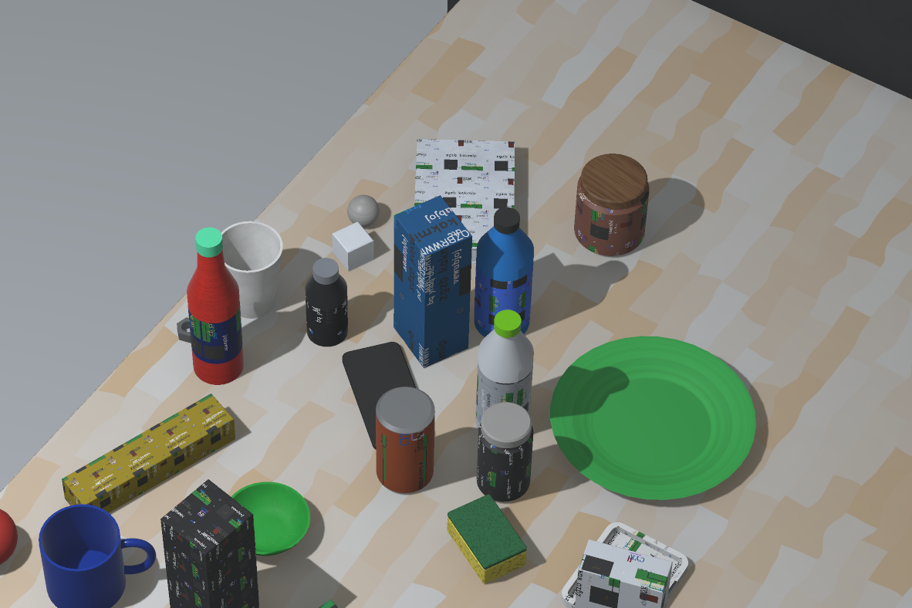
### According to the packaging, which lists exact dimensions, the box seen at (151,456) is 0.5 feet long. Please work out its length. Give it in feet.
0.5 feet.

